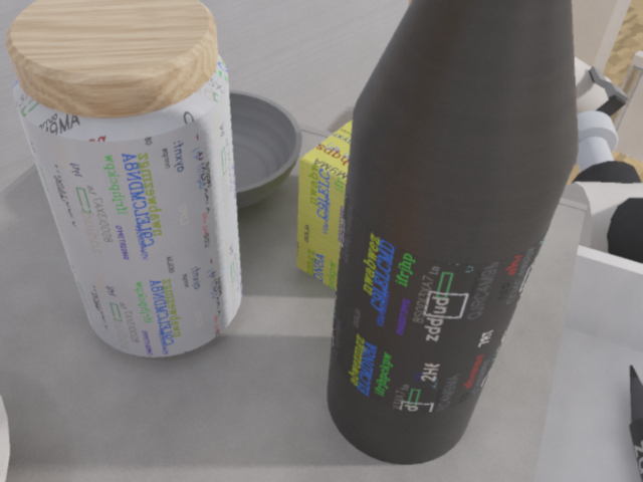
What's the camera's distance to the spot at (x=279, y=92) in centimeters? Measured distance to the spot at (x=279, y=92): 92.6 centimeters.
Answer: 92.6
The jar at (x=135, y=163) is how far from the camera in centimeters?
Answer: 20.3
